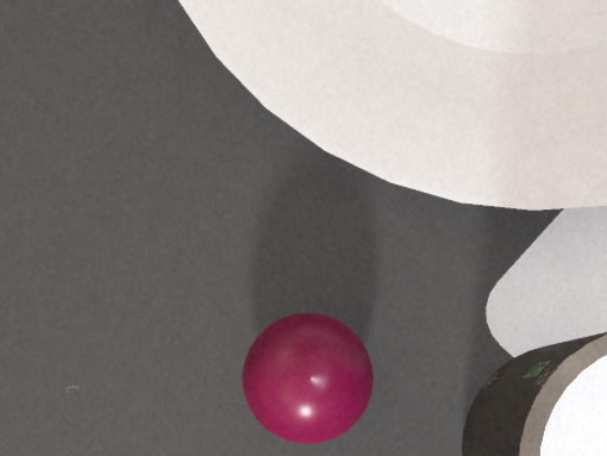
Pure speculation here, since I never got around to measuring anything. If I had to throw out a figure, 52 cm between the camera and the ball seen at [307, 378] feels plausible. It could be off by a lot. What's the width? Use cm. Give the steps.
Depth ~ 39.4 cm
Endpoints: (242, 378), (373, 378)
Apparent size = 373 - 242 = 131 px
Focal length ~ 1320 px
Physical size = depth * apparent size / focal length = 39.4 * 131 / 1320 = 3.9 cm
